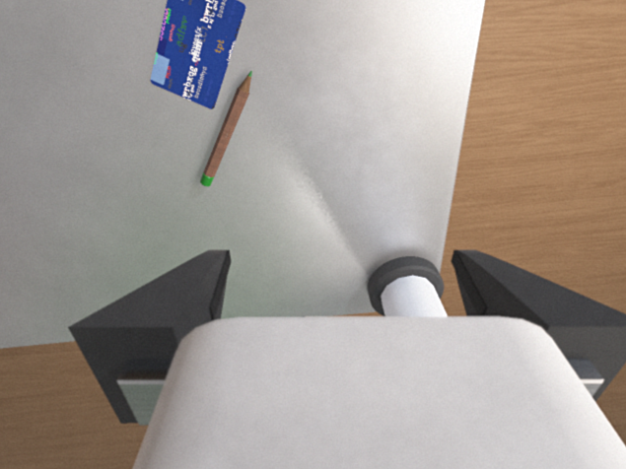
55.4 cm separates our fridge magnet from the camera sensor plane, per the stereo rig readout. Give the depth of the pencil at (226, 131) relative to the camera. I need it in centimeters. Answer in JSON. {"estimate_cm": 32}
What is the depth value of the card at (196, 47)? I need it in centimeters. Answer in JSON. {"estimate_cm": 28.9}
